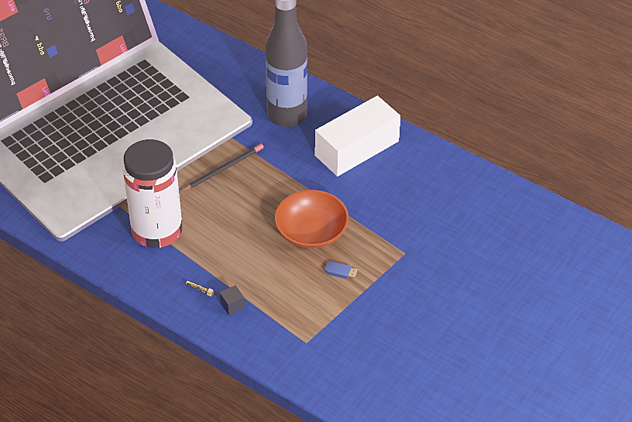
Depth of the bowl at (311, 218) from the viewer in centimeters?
200 centimetres
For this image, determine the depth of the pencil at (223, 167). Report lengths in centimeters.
206 centimetres
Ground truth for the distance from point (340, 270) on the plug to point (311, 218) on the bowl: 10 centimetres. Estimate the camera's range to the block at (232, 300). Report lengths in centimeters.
182 centimetres
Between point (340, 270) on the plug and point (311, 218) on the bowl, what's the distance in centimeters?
10 centimetres
